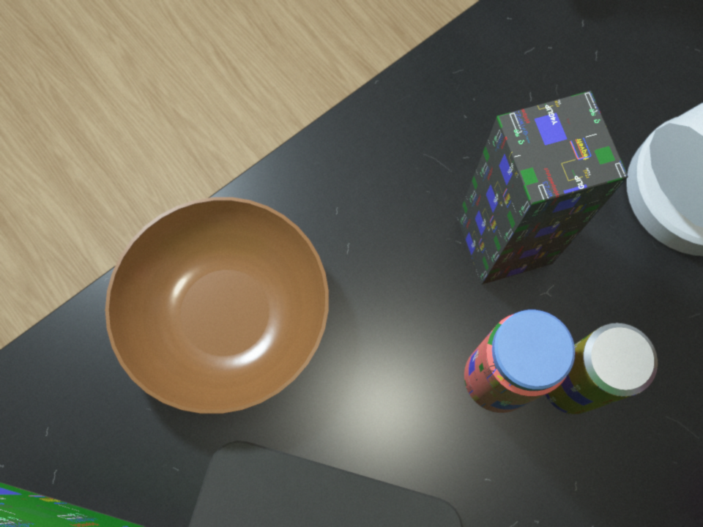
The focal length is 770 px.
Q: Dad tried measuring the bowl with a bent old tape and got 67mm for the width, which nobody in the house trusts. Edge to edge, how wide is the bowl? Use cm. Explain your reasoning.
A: Depth ≈ 65.7 cm
Edge pixels: (105, 305), (328, 305)
Size in the image = 328 − 105 = 223 px
Physical size = depth × size in the image ÷ focal length = 65.7 × 223 ÷ 770 = 19.0 cm
